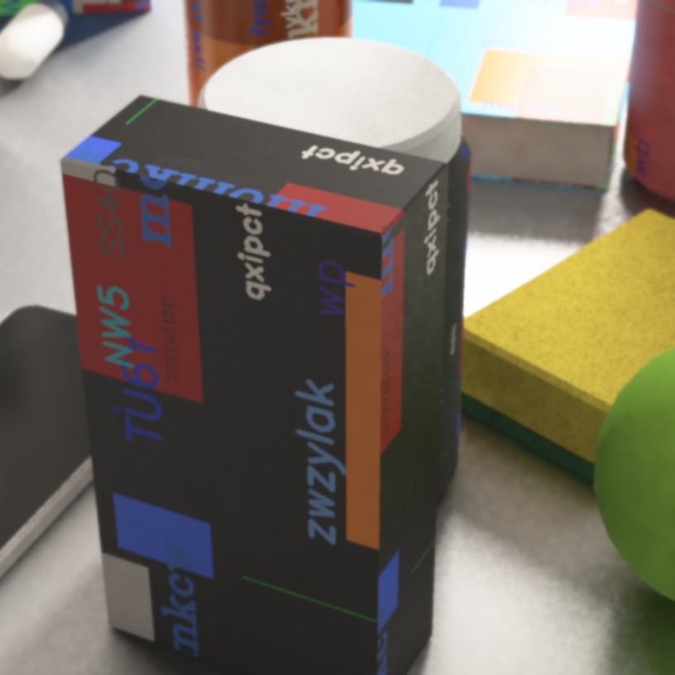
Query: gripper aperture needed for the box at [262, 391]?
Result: 9.4 centimeters or so.
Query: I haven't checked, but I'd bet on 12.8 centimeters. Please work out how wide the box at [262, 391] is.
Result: About 9.4 centimeters across.
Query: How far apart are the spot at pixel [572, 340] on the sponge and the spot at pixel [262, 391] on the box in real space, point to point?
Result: I get 17.3 centimeters.
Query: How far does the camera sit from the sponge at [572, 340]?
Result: Close to 61.2 centimeters.
